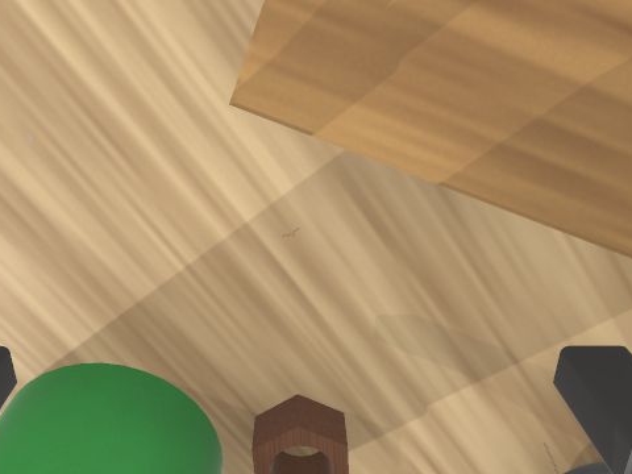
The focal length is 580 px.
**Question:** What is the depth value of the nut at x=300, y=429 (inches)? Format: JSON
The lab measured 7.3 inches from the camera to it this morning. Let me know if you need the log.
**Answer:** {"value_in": 7.3}

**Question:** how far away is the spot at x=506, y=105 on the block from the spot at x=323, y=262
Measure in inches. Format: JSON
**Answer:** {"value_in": 3.5}

